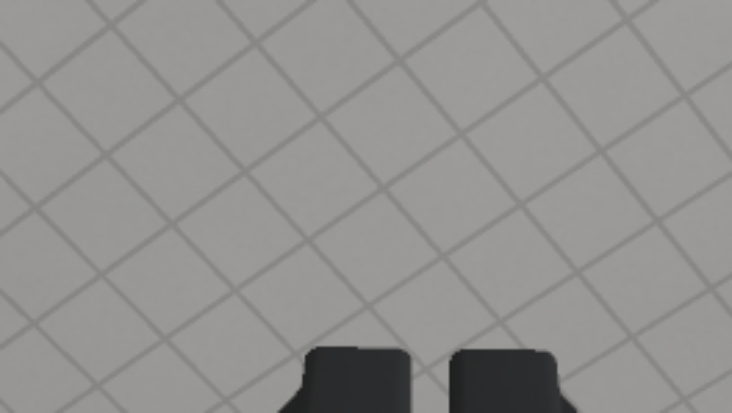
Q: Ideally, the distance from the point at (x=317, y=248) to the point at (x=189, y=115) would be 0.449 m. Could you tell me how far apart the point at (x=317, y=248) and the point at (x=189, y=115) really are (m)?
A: 0.017
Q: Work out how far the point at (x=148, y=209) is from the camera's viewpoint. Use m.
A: 0.156
